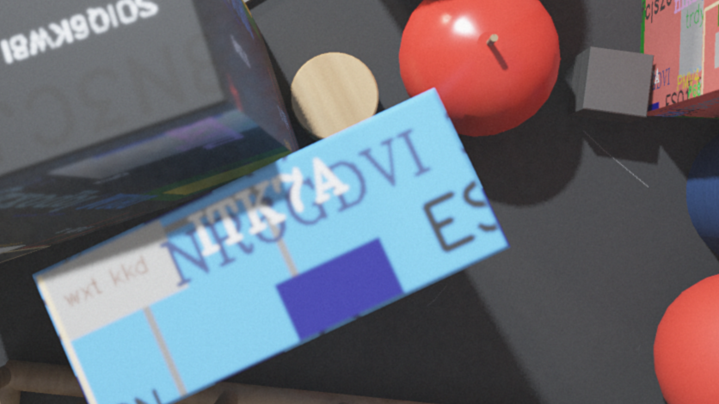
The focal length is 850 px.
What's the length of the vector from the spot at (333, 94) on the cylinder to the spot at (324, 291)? 16.5 centimeters
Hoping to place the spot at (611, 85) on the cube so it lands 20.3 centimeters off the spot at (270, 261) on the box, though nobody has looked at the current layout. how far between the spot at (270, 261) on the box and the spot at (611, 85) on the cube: 20.7 centimeters
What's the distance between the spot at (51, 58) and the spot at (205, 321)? 5.8 centimeters
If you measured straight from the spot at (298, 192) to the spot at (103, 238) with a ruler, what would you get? 21 centimeters
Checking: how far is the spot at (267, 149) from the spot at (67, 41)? 11 centimeters
